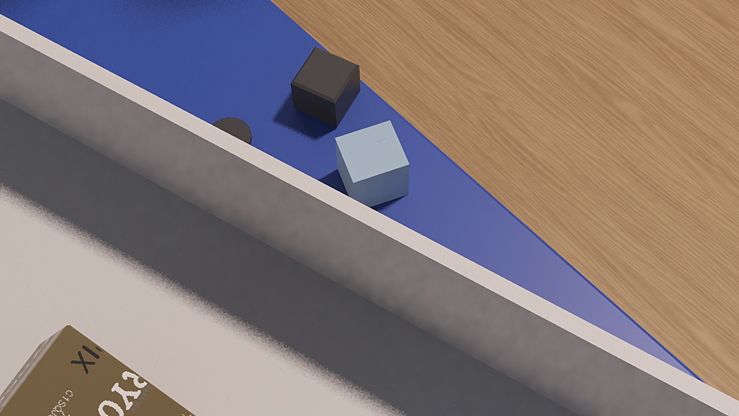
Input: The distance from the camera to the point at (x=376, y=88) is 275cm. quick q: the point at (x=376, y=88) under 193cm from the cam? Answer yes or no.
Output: no
